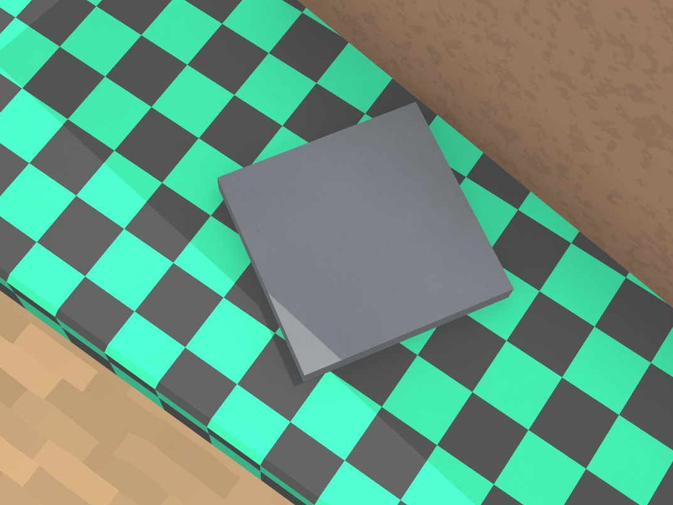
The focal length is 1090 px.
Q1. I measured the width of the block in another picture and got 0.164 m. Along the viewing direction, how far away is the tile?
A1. approximately 0.3 m

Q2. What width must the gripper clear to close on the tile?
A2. approximately 0.063 m

